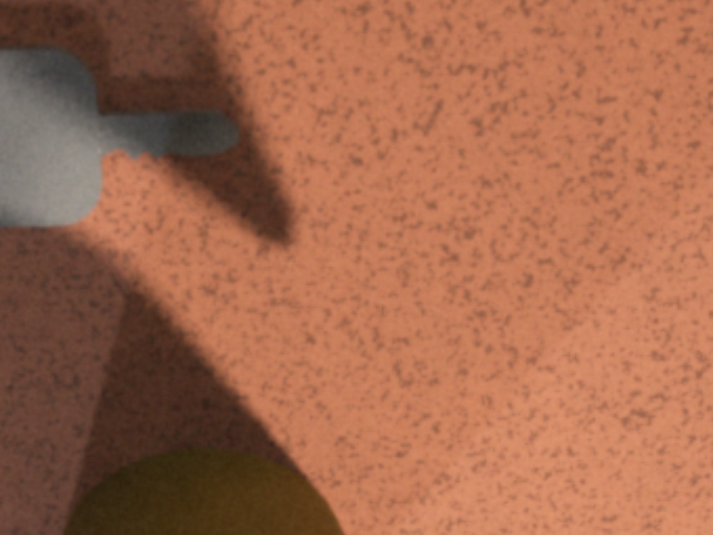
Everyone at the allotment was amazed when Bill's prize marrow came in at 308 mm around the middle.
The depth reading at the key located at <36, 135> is 123 mm.
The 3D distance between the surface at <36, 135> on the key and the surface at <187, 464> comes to 60 mm.
